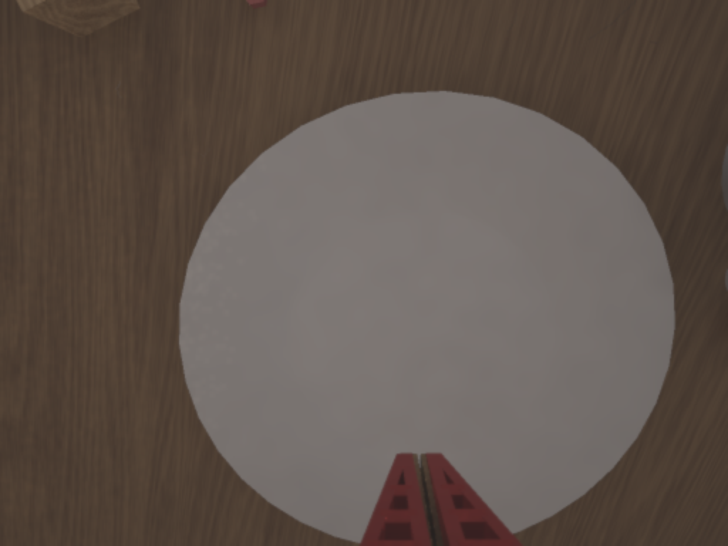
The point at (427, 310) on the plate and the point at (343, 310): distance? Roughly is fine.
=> 4 cm.
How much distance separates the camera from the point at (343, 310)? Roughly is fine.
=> 20 cm.
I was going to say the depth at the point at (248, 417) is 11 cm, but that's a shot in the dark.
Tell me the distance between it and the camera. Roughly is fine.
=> 21 cm.
